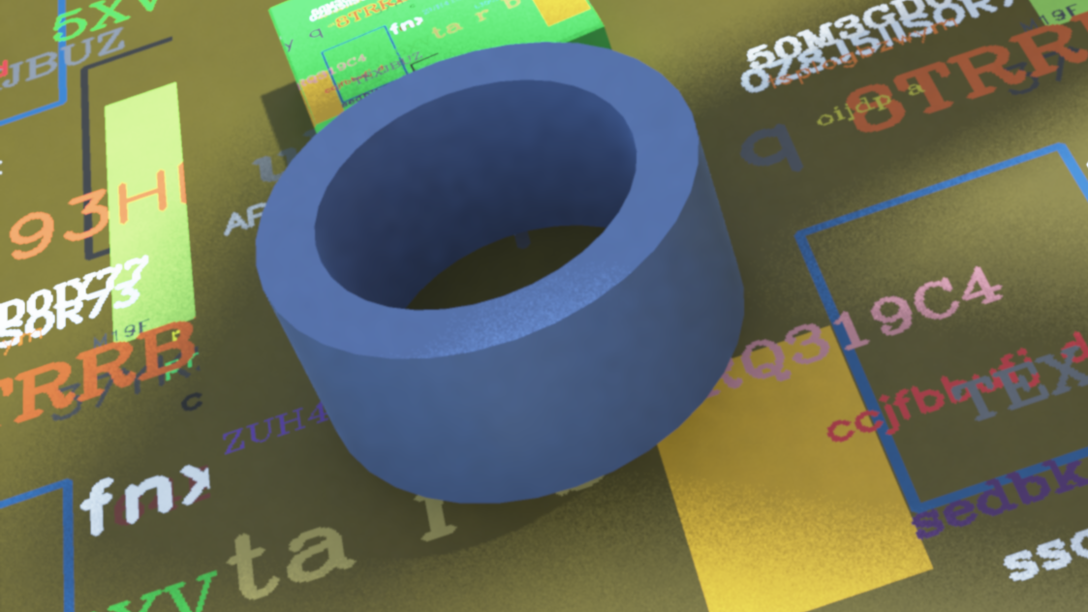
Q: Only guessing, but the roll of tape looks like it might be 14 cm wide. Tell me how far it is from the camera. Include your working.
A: Actual span ≈ 10.0 cm
Edges: (289, 339), (720, 209)
Span in the image = √((720 − 289)² + (339 − 209)²) = 450 px
Focal length ≈ 2120 px
Distance from the camera = focal length × actual span ÷ span in the image = 2120 × 10.0 ÷ 450 = 47.1 cm
